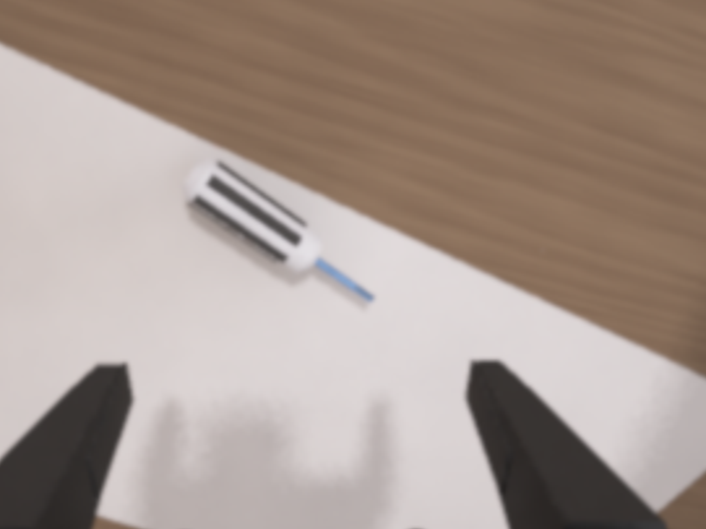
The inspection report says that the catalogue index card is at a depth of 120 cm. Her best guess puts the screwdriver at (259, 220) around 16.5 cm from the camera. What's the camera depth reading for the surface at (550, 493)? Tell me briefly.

I'd estimate 10.6 cm.

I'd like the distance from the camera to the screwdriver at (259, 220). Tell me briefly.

Estimated at 20.3 cm.

